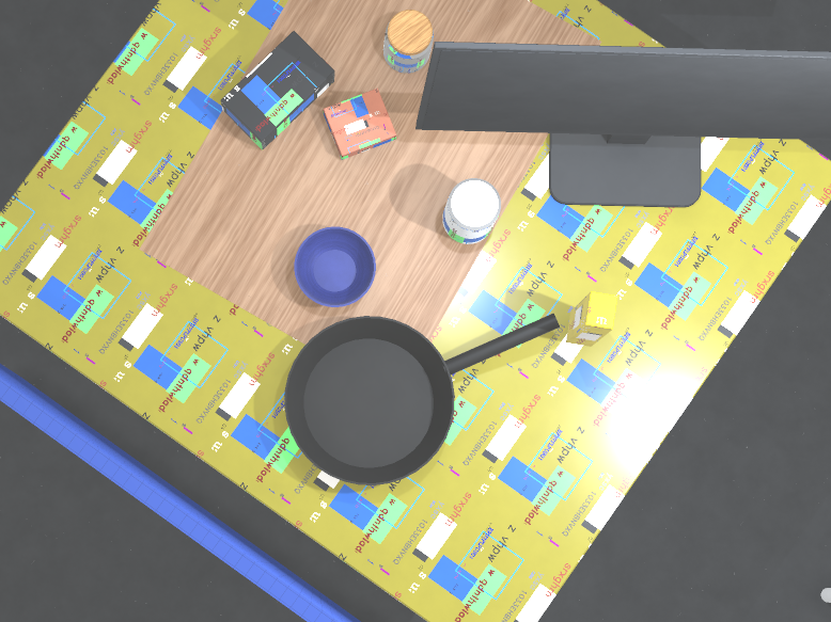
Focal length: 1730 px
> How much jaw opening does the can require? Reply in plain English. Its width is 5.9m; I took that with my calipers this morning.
About 0.07m, going by the photo. Is 5.9m a typo?
